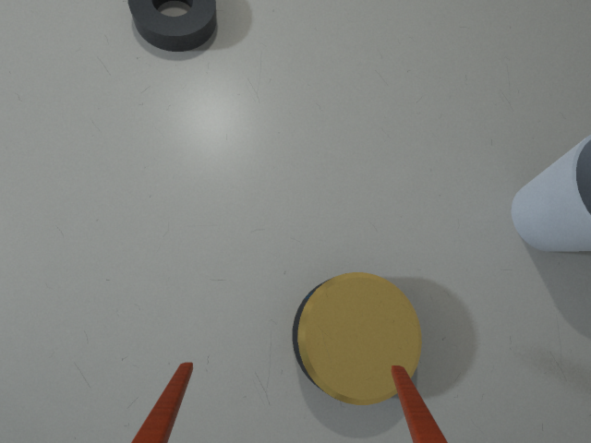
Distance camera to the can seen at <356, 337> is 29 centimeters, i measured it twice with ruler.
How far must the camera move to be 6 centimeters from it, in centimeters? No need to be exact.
23 centimeters
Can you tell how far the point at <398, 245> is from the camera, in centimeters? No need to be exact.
~35 centimeters
